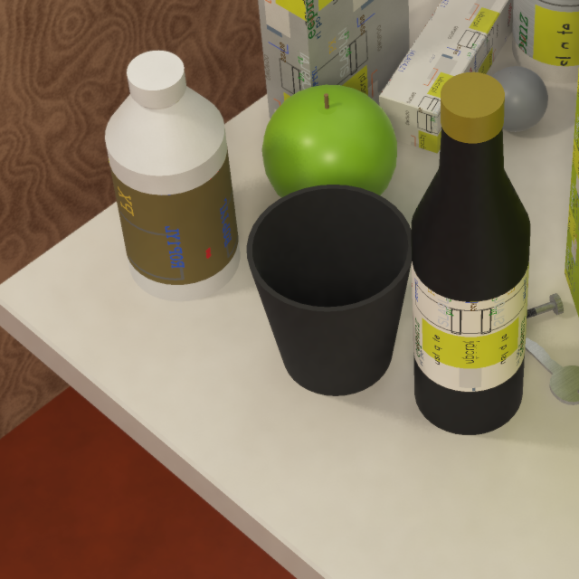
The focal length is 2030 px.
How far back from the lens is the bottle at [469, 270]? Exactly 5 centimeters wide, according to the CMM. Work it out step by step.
Actual size = 5.0 cm (as stated)
Edge pixels: (412, 253), (528, 253)
Size in the image = 528 - 412 = 116 px
Distance = focal length * actual size / size in the image = 2030 * 5.0 / 116 = 87.5 cm
